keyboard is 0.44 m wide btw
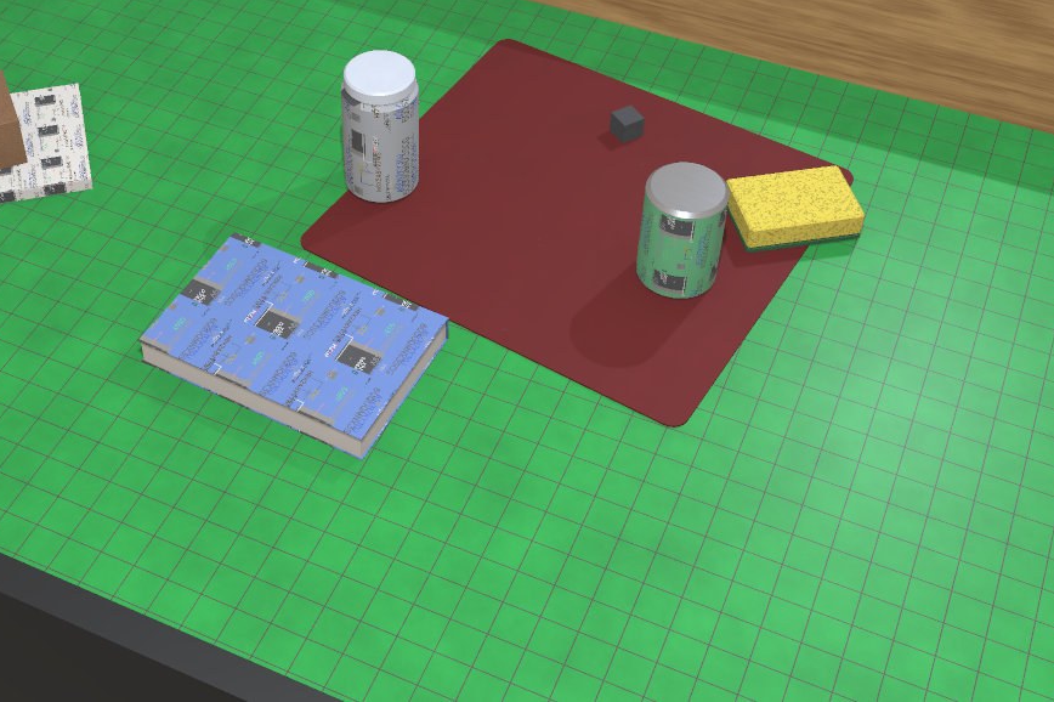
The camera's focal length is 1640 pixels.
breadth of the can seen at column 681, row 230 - 0.07 m.
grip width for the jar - 0.07 m.
